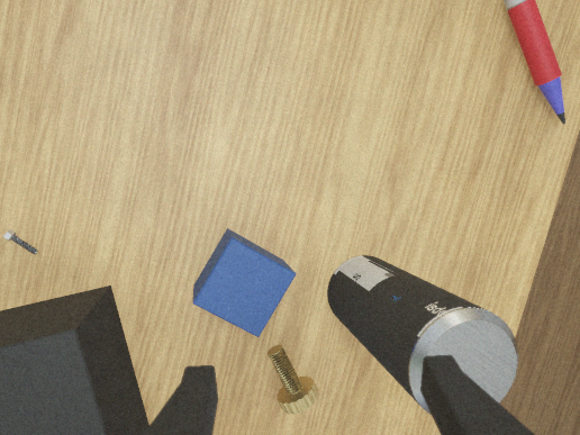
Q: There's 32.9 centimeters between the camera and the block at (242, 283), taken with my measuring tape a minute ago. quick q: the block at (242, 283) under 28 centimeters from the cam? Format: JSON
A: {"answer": false}
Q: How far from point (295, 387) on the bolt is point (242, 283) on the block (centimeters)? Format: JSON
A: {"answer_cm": 12}
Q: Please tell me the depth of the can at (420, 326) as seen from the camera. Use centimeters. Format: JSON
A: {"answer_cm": 24.7}
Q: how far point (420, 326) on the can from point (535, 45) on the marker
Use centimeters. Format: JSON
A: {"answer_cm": 30.1}
